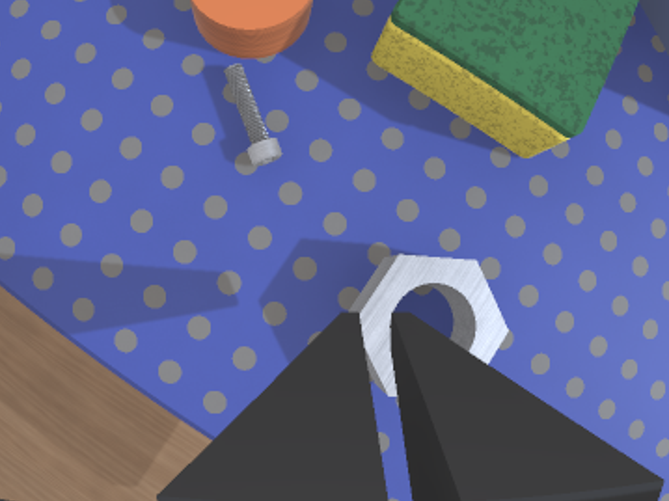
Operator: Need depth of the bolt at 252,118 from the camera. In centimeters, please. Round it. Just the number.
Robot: 17
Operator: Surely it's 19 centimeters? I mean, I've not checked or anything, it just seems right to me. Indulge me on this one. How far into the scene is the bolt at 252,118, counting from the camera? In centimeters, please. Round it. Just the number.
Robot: 17
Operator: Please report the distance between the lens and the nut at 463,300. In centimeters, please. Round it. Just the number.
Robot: 17
